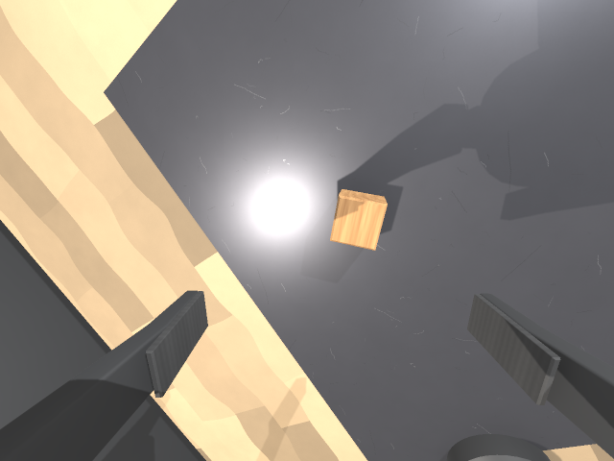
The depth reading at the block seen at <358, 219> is 0.161 m.
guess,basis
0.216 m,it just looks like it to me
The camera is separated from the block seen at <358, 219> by 0.161 m.
